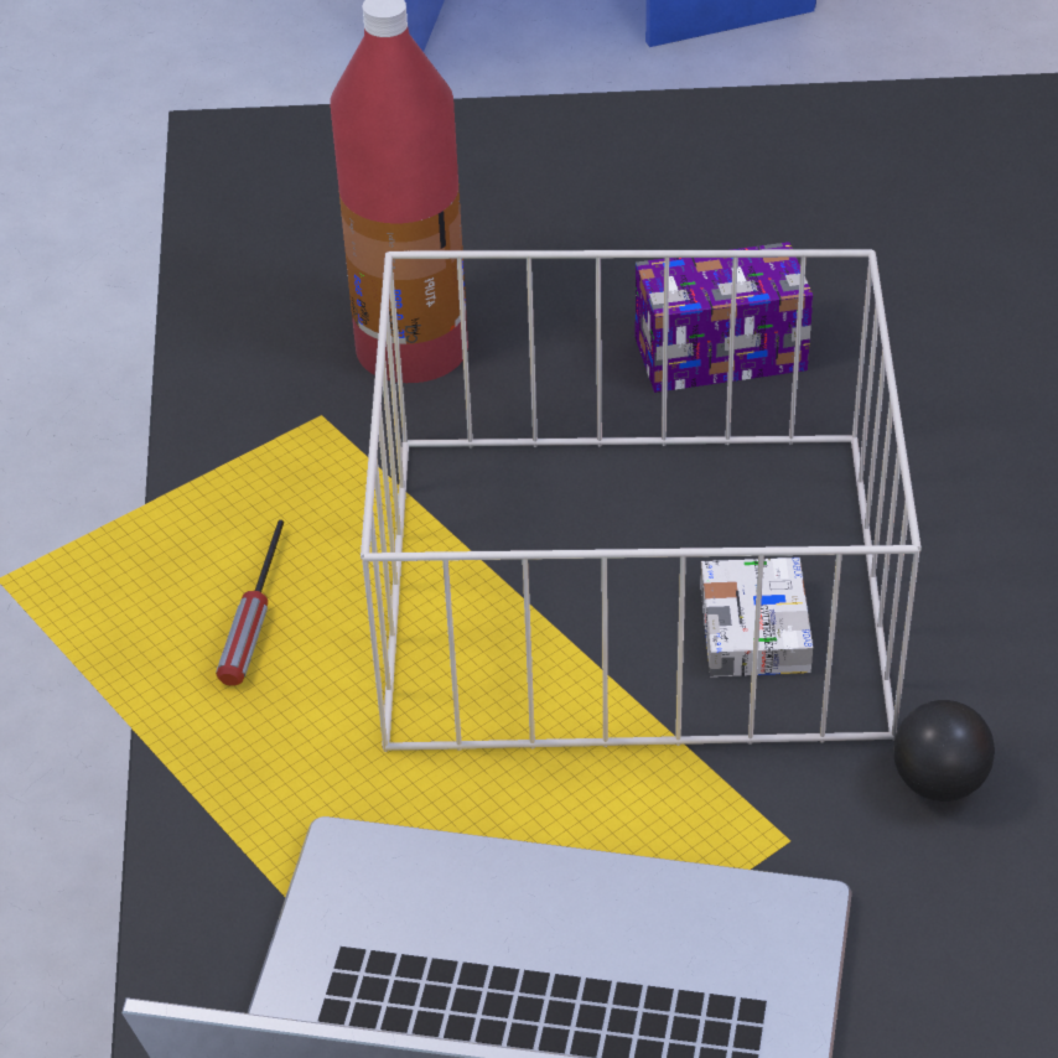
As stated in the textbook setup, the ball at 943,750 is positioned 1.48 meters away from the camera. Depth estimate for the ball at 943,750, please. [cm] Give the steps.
Distance ≈ 148.0 cm (from the question)
There's nothing to calculate: the depth is 148.0 cm.
